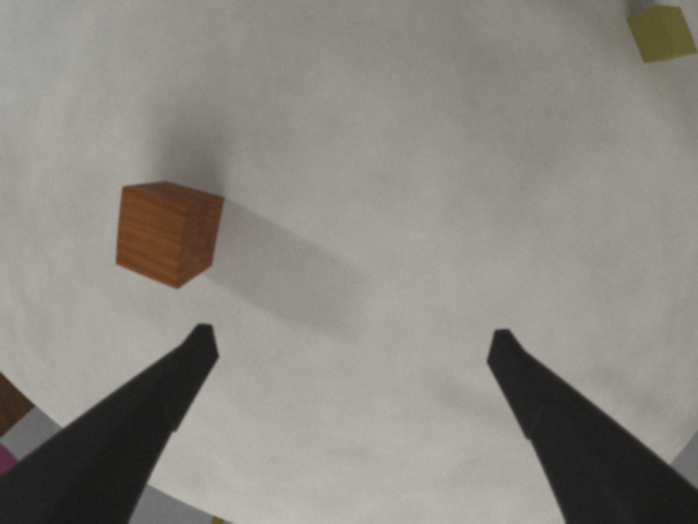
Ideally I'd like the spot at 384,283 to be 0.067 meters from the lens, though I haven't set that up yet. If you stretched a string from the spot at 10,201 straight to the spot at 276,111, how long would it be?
They're about 0.22 meters apart.
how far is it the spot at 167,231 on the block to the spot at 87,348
Straight line: 0.147 meters.
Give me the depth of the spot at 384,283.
Around 0.143 meters.
